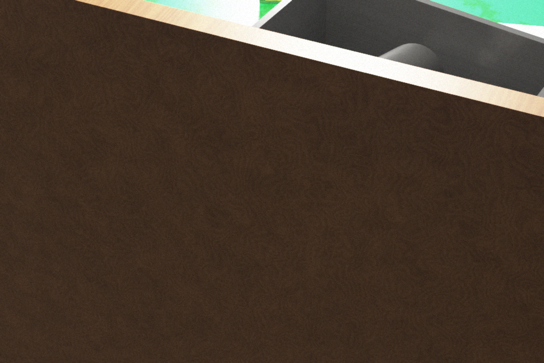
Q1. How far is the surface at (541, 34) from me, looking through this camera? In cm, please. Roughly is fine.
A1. approx. 155 cm

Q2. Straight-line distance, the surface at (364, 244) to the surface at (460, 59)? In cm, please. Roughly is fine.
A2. approx. 60 cm

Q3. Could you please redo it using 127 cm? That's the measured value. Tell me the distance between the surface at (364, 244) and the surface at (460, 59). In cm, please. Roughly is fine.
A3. 127 cm

